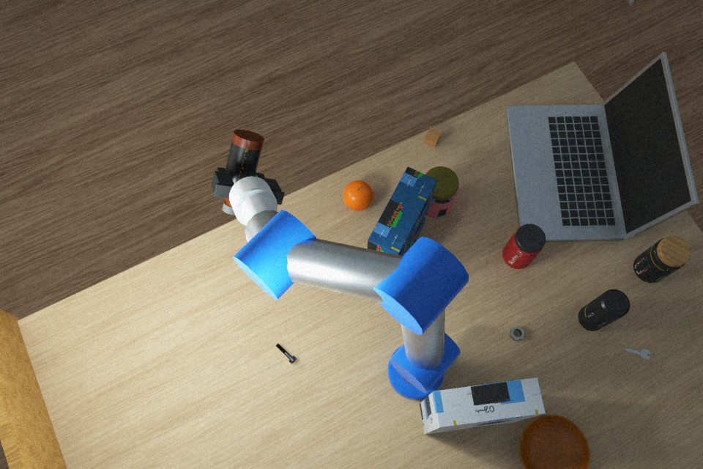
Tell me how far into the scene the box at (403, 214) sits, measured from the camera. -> 1.122m
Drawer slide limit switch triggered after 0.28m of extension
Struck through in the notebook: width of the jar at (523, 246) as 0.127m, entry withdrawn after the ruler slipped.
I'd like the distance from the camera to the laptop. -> 1.396m
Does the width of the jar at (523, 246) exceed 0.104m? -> No
